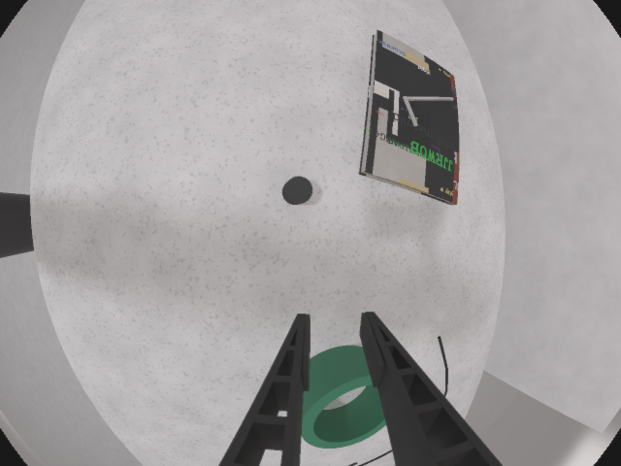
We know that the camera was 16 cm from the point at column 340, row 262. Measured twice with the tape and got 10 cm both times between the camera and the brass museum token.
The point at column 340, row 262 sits 16 cm from the camera.
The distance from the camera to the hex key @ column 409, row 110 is 15.5 cm.
